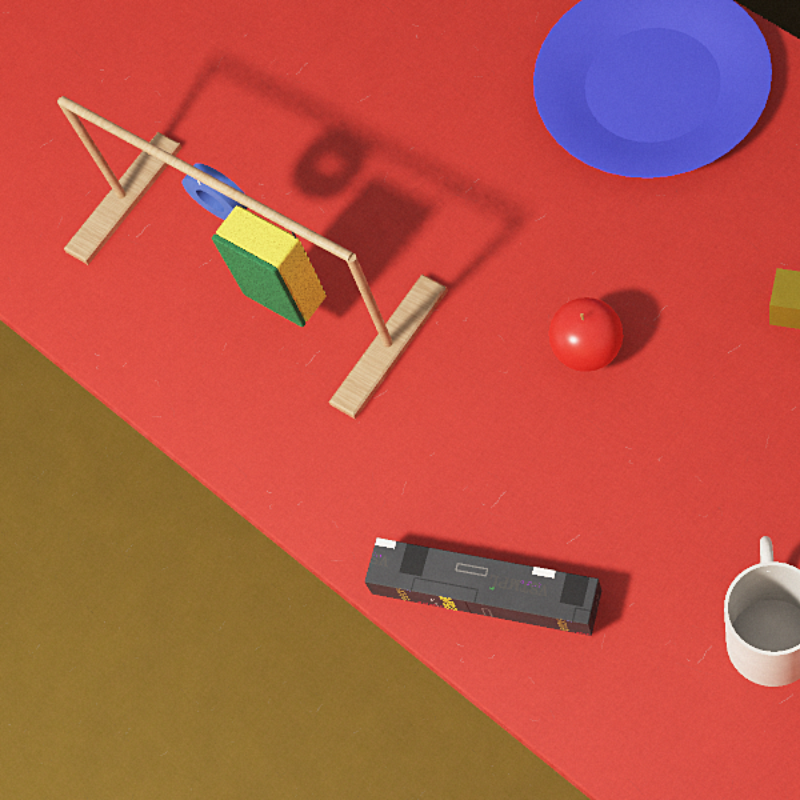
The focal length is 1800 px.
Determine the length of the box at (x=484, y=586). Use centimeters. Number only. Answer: 21
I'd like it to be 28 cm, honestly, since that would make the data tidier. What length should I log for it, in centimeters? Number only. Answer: 21
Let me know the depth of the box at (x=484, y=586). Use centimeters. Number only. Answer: 161
